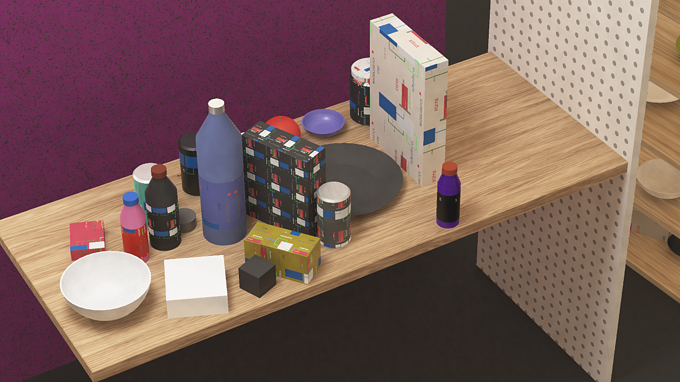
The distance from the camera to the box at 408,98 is 3.27 m.
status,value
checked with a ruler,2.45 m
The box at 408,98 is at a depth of 2.45 m.
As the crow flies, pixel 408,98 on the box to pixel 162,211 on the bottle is 0.41 m.
